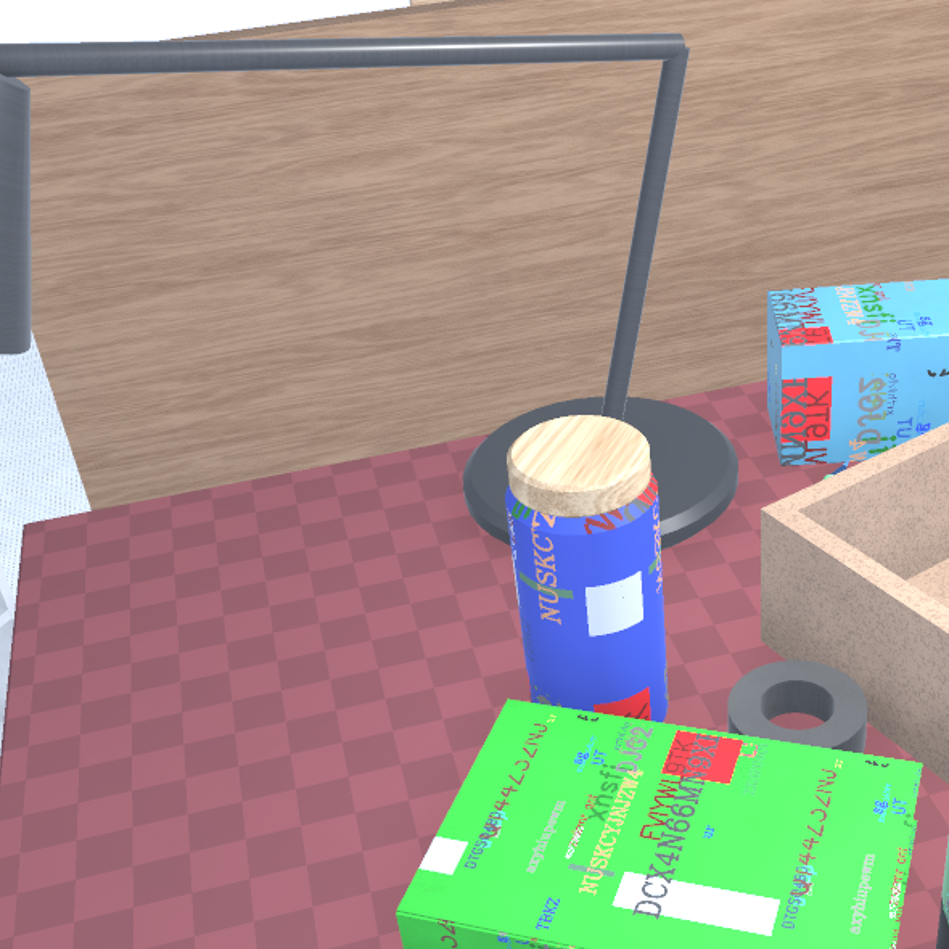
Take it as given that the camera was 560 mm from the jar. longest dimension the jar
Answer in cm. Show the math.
Distance = 56.0 cm (given)
Endpoints: (577, 415), (592, 711)
Apparent size = sqrt((592 - 577)^2 + (711 - 415)^2) = 296 px
Focal length ≈ 1430 px
True size = distance * apparent size / focal length = 56.0 * 296 / 1430 = 11.6 cm
